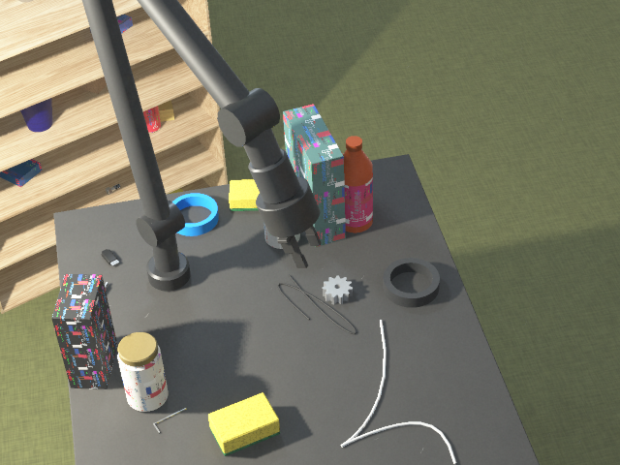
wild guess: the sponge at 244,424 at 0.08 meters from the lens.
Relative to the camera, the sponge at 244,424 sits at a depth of 1.94 meters.
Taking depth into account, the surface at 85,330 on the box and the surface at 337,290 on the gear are 0.47 meters apart.
